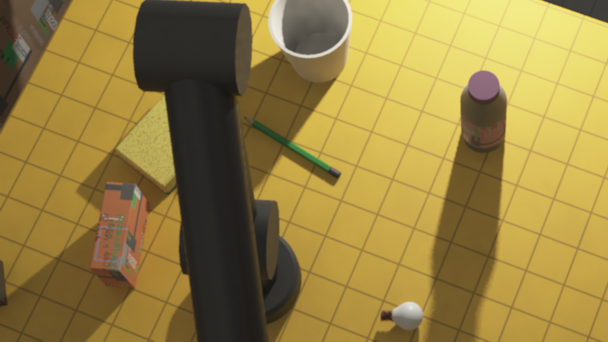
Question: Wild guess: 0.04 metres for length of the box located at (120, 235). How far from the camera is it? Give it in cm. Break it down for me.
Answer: Real span ≈ 10.1 cm
Edge pixels: (111, 285), (129, 184)
Span in the image = √((129 - 111)² + (285 - 184)²) = 103 px
Focal length ≈ 1450 px
Depth = focal length · real span / span in the image = 1450 · 10.1 / 103 = 142.2 cm
